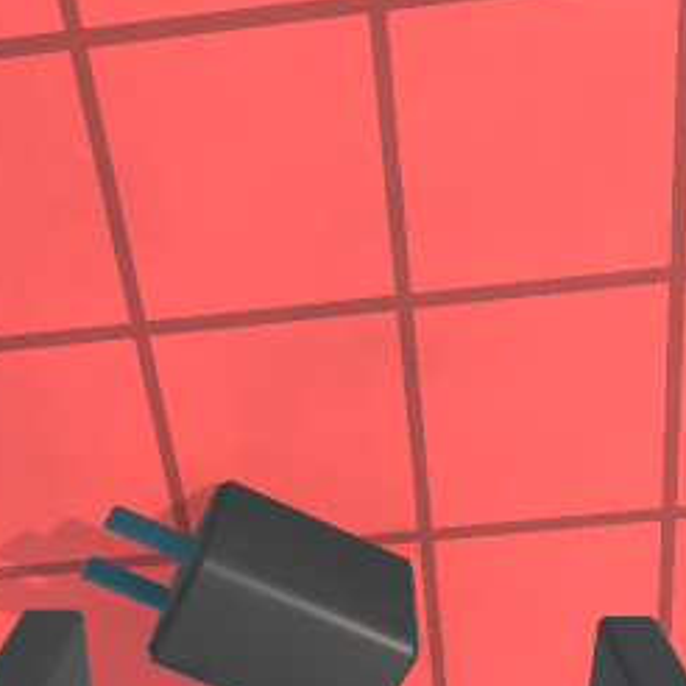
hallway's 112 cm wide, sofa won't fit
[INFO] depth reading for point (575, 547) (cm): 20
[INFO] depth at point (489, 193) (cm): 17
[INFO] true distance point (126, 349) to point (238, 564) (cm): 5
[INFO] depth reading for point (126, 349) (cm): 19
